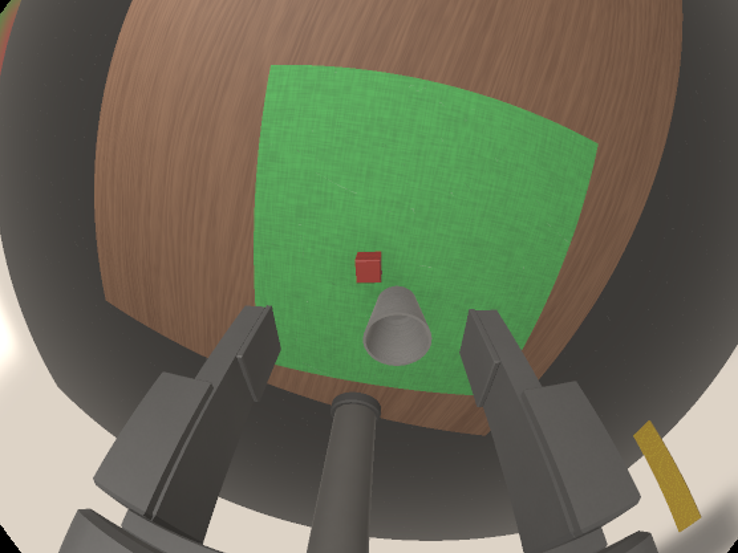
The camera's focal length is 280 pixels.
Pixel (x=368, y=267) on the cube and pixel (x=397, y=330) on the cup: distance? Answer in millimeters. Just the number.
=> 99
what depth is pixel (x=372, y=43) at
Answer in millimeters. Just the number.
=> 235
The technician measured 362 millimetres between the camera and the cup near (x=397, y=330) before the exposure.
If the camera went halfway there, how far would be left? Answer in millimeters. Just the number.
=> 181
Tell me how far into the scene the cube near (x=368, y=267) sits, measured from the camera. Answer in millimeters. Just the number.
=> 321
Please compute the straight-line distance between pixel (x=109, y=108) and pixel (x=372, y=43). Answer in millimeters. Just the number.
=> 438
